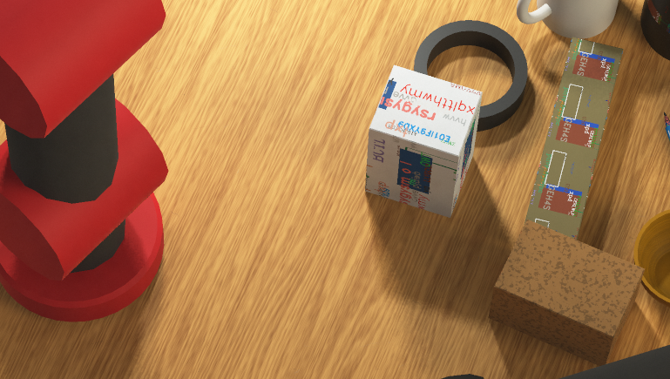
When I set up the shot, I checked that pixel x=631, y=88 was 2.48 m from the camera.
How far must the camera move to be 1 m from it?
That would be 1.48 m.
